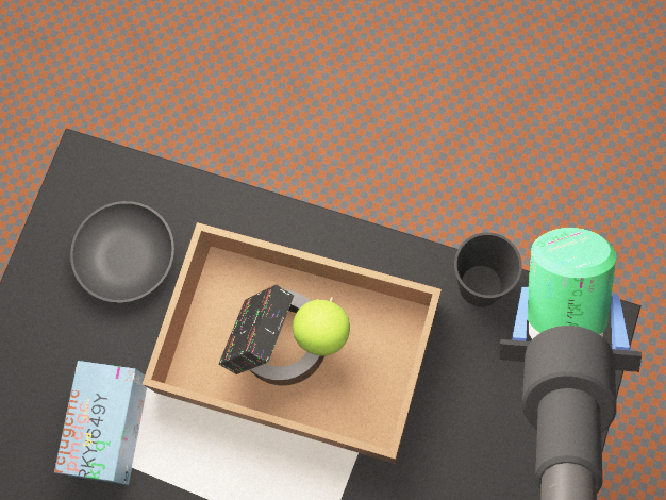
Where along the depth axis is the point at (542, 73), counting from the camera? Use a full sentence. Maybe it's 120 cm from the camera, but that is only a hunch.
The camera sees the point at (542, 73) at a depth of 208.7 cm.
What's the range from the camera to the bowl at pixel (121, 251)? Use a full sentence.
Along the camera's viewing axis, the bowl at pixel (121, 251) is 139.8 cm out.
